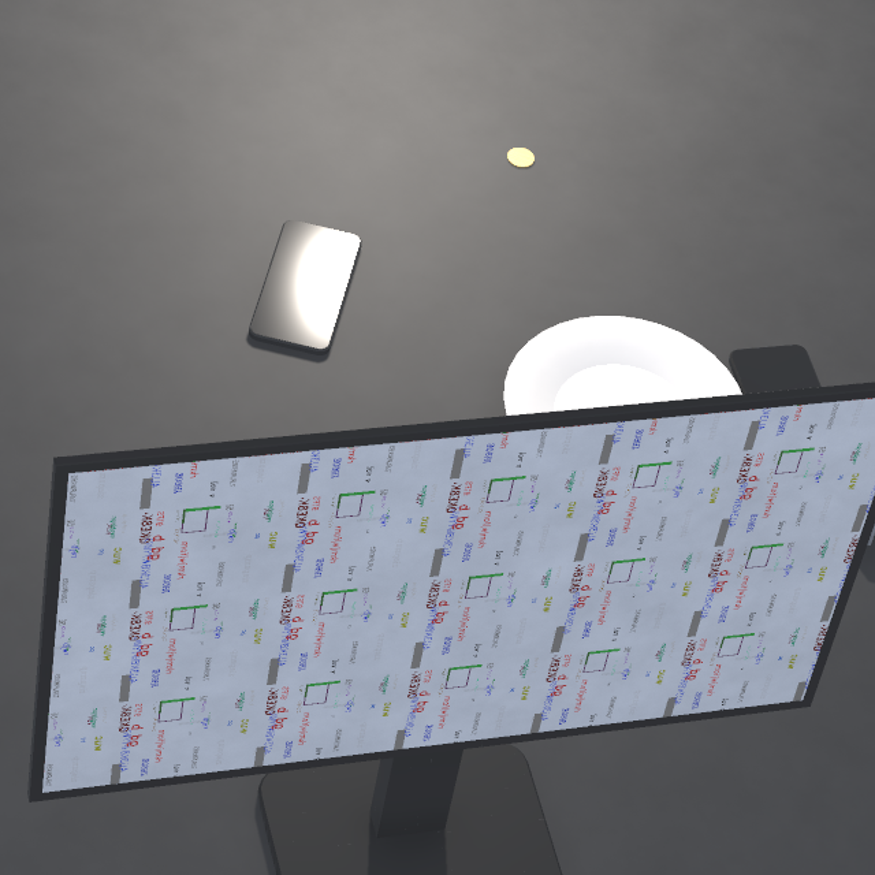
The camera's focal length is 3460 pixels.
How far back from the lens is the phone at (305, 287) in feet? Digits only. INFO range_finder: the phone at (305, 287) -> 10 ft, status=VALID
10
